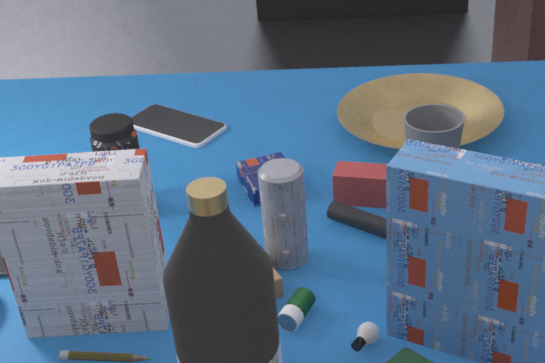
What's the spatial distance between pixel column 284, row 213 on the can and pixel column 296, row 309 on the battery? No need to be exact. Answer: 12 centimetres
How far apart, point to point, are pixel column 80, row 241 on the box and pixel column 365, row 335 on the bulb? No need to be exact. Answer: 32 centimetres
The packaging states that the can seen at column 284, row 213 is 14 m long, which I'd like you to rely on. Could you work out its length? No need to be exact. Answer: That 14 m doesn't fit this picture. I'd estimate 14 centimetres.
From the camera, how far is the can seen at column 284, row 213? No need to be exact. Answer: 101 centimetres
